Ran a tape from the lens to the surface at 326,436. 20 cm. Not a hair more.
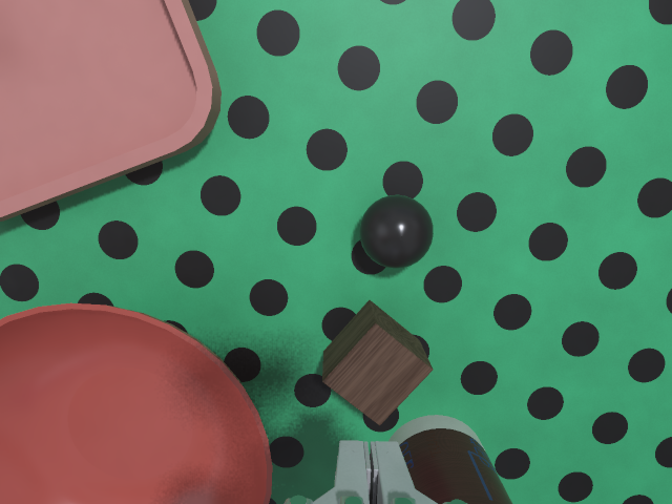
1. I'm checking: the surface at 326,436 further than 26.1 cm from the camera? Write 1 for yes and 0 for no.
0
